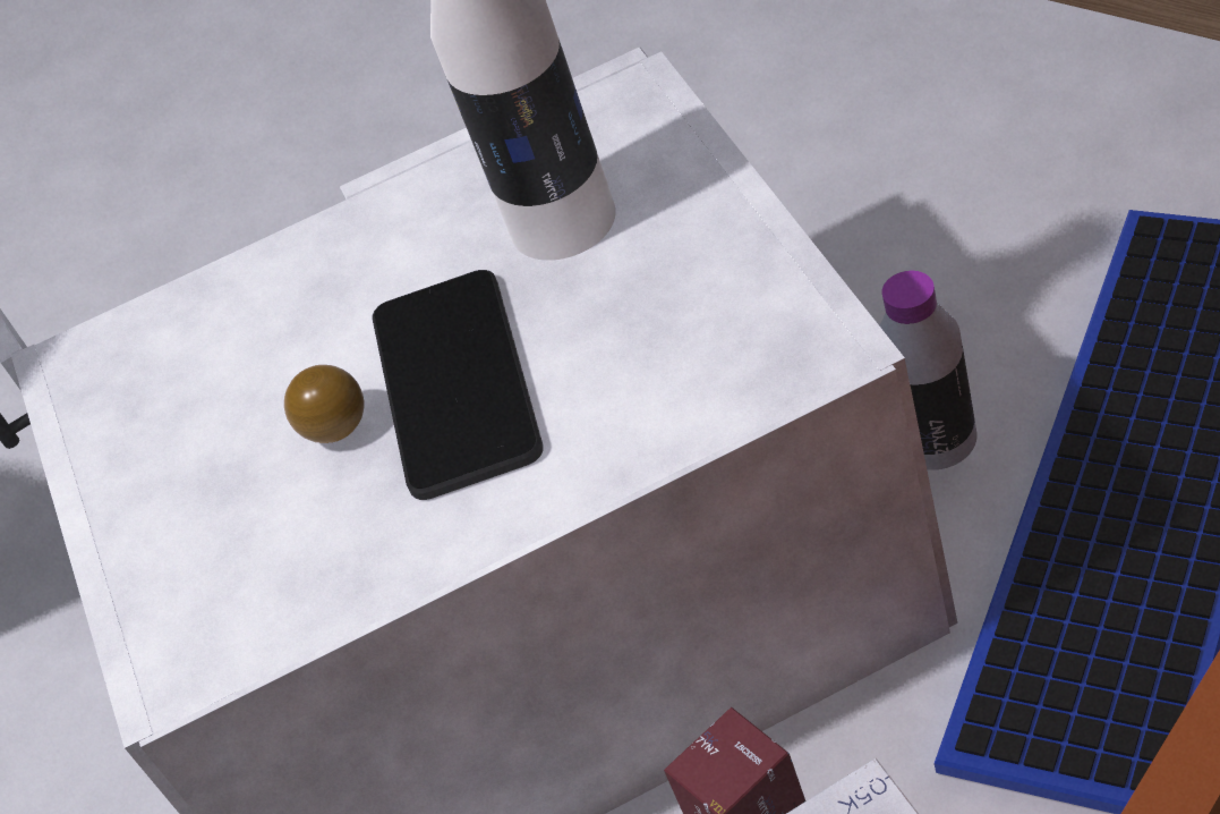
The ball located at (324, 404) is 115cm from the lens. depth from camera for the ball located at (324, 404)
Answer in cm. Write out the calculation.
Depth = 115.0 cm (as stated)
There's nothing to calculate: the depth is 115.0 cm.
